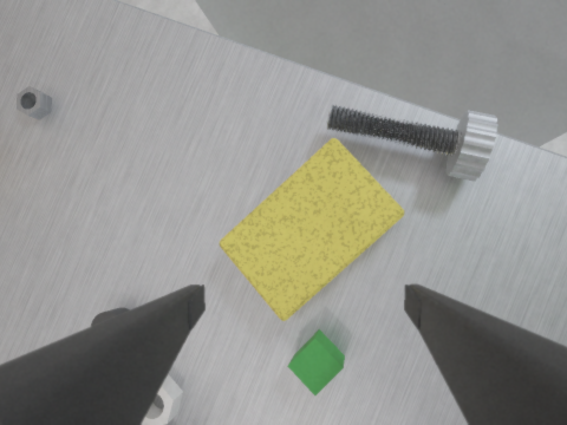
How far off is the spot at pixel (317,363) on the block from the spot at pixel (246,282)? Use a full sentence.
The distance from the spot at pixel (317,363) on the block to the spot at pixel (246,282) is 7 cm.

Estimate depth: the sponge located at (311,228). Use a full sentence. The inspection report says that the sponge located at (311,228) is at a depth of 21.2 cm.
The distance from the camera to the sponge located at (311,228) is 21.2 cm.

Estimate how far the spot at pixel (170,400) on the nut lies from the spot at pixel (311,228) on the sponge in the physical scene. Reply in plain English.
Straight-line distance, the spot at pixel (311,228) on the sponge to the spot at pixel (170,400) on the nut: 14.1 cm.

